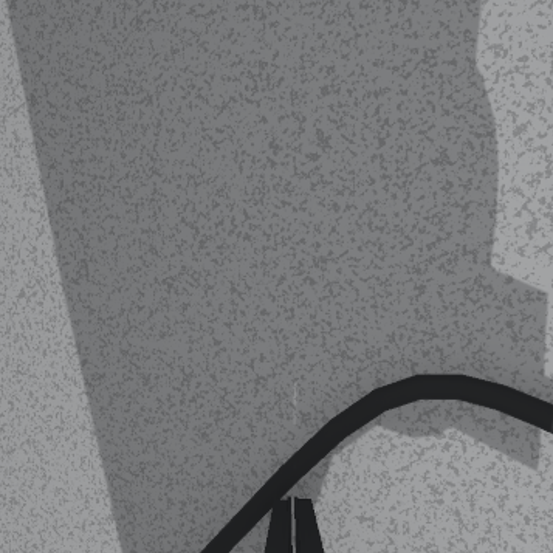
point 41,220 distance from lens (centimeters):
18
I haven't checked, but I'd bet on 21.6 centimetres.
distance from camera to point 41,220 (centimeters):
18
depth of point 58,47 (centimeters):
17.4
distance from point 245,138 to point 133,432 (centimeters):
8.6
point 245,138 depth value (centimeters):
15.3
